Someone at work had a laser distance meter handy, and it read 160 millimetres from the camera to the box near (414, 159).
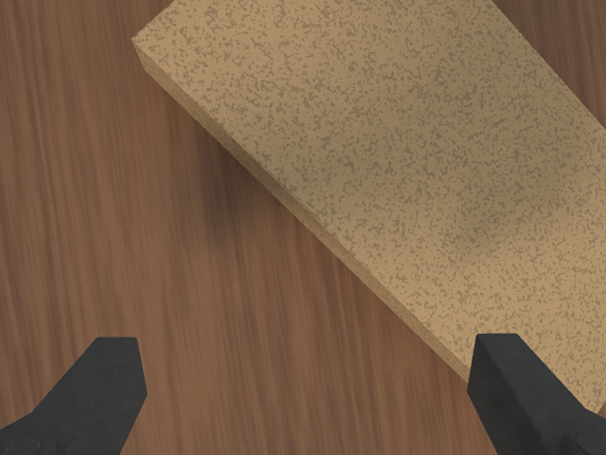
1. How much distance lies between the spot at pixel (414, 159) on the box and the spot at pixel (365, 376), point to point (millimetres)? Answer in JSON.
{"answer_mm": 94}
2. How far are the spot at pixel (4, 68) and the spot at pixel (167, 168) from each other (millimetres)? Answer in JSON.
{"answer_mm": 70}
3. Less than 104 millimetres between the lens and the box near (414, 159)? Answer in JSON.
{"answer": false}
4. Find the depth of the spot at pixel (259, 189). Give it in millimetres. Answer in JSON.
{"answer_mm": 177}
